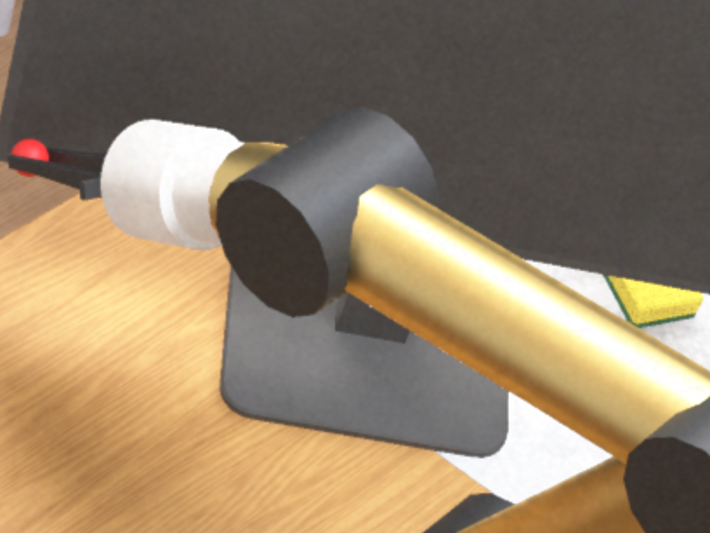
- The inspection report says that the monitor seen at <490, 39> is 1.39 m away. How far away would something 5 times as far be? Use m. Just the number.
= 6.95
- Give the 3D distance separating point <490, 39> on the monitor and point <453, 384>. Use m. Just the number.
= 0.26
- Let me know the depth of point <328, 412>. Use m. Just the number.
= 1.54
